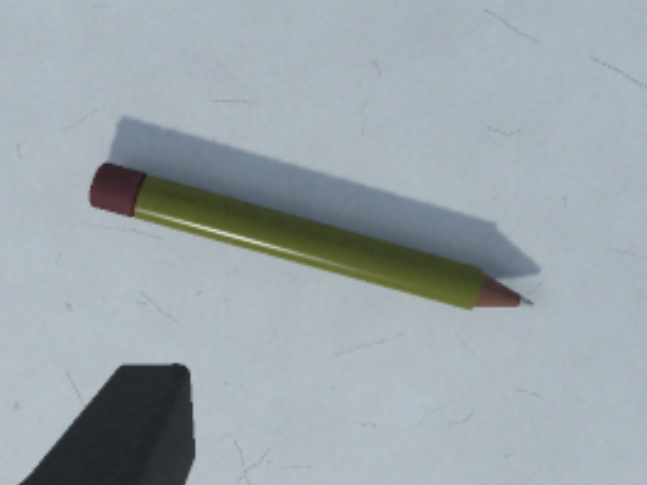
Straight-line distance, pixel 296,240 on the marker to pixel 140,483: 12.5 cm.
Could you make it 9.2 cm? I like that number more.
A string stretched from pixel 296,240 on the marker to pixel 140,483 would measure 12.5 cm.
